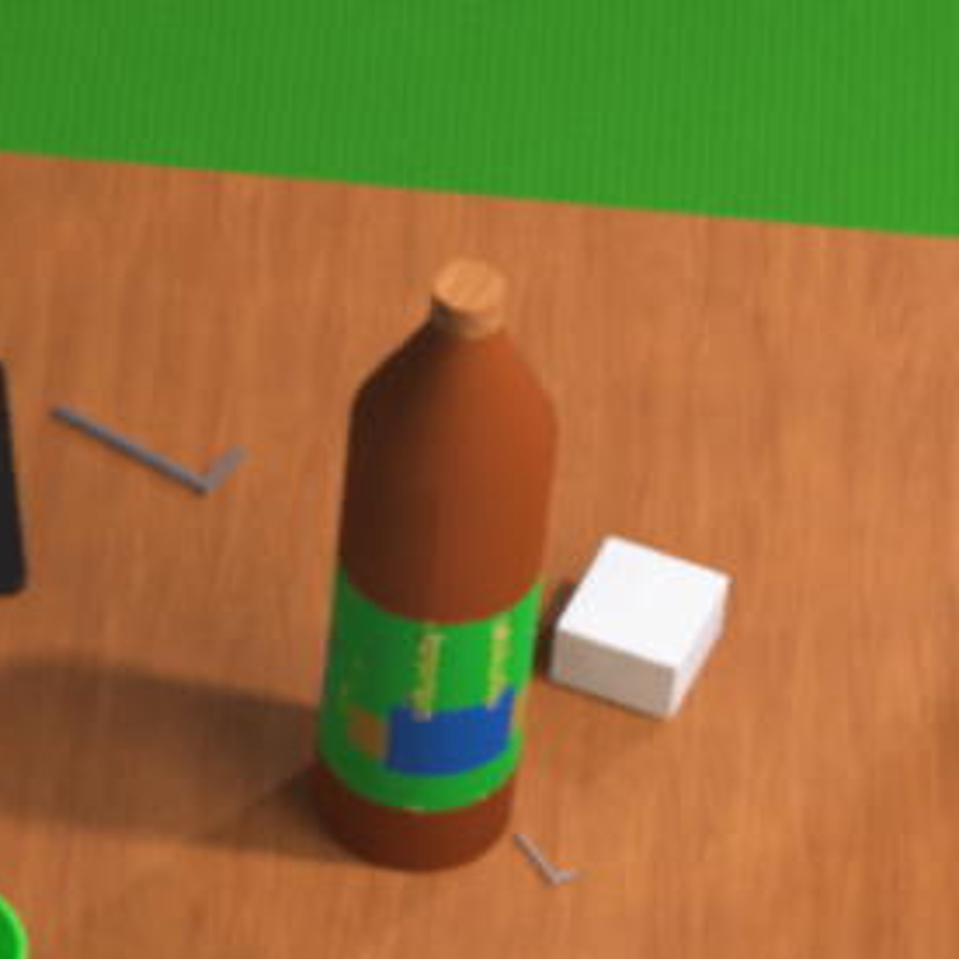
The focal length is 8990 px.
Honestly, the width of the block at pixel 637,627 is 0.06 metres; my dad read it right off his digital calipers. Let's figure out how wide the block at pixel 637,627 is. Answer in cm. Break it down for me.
Actual size = 6.0 cm (your figure)
Answer: 6.0 cm
